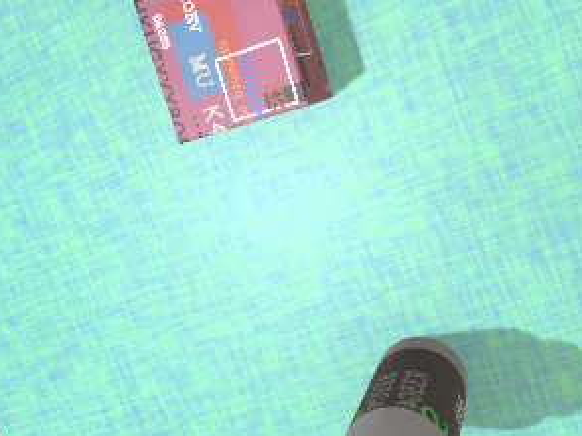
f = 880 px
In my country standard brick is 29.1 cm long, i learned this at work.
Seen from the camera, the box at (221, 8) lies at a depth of 35.2 cm.
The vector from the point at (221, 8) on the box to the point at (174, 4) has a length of 2 cm.
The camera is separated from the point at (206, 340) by 43.7 cm.
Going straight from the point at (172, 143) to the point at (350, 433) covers 16.8 cm.
